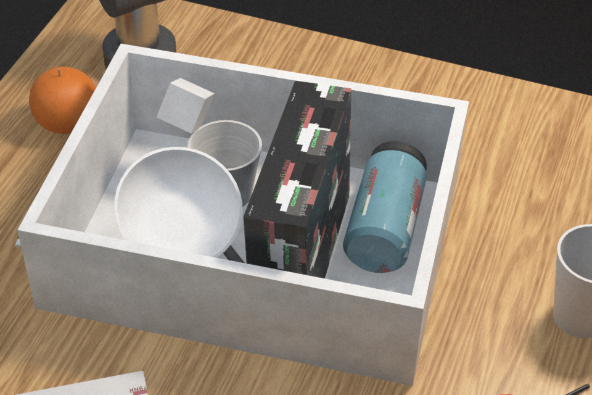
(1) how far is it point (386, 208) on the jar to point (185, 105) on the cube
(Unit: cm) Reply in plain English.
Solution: roughly 24.4 cm
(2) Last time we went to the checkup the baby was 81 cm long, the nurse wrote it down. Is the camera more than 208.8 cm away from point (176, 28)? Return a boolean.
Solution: false
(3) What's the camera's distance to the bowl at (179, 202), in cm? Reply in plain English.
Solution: It's about 128.5 cm away.
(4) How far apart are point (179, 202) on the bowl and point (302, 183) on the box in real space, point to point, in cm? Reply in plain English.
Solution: Roughly 17.2 cm in a straight line.
